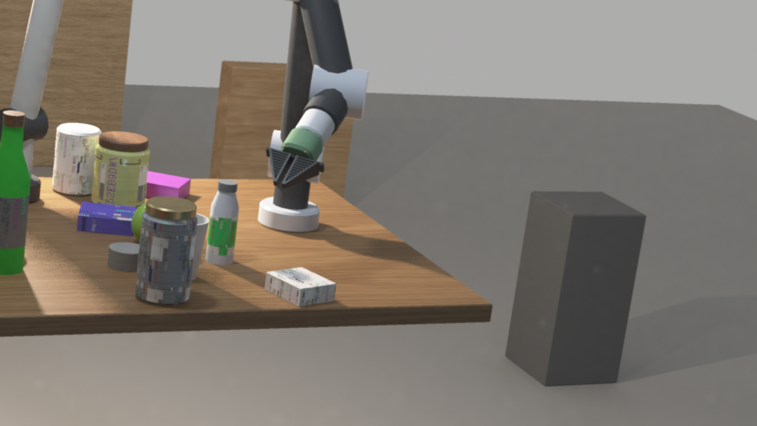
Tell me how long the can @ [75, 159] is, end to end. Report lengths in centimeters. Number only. 12
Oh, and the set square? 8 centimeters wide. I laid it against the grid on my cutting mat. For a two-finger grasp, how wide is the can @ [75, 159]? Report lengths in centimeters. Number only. 7
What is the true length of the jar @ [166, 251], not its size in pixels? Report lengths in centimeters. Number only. 15
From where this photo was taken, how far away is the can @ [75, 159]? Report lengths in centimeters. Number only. 293
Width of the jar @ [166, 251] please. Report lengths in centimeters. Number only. 8
